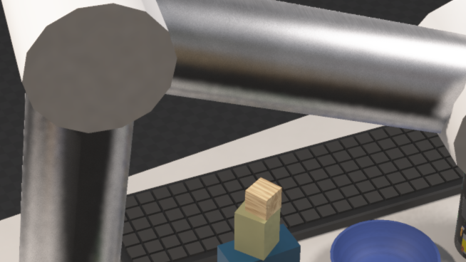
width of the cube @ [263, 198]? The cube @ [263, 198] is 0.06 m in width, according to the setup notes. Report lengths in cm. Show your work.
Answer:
True span = 6.0 cm (from the question)
No estimate is needed, so the answer is 6.0 cm.
